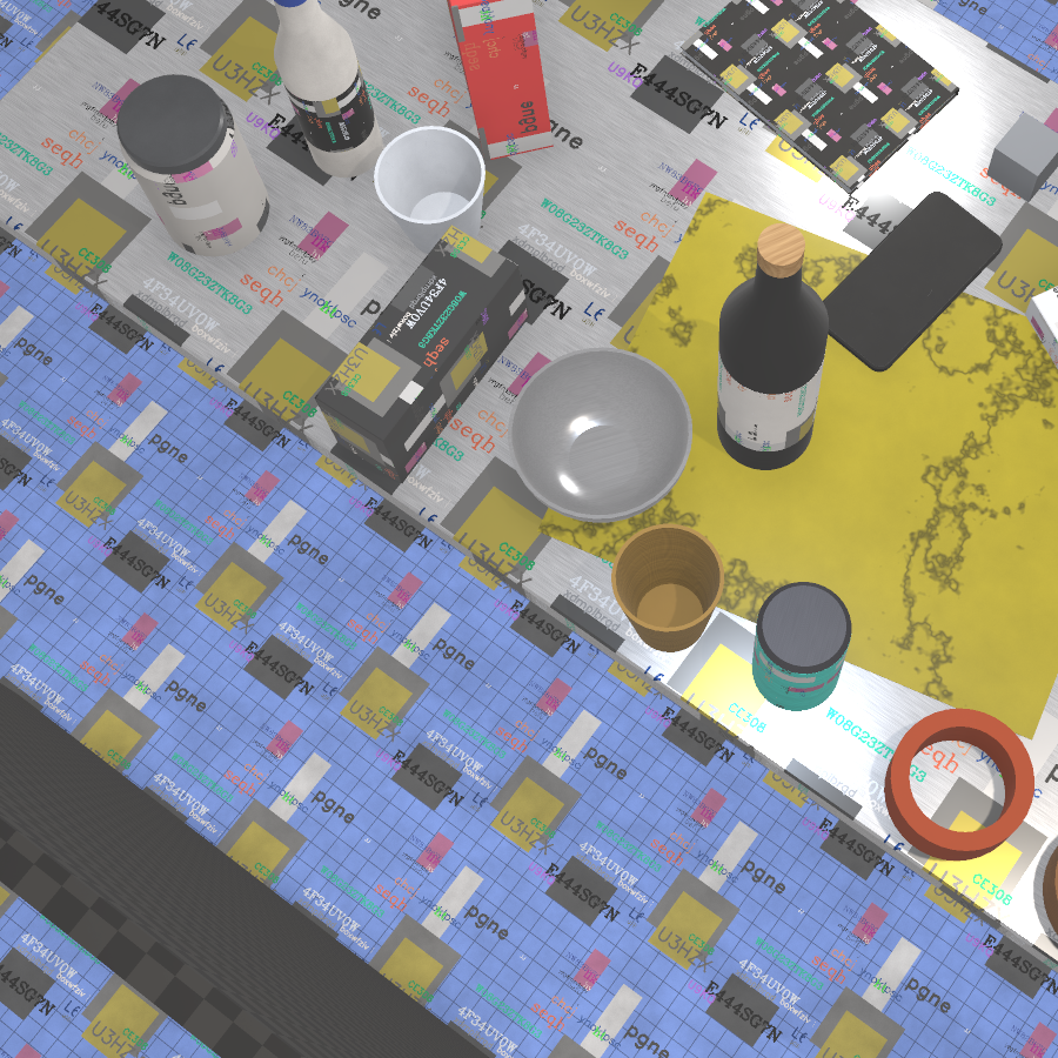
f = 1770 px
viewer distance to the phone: 1.44m
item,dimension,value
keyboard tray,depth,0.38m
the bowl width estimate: 0.14m
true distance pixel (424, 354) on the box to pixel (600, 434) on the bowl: 0.16m
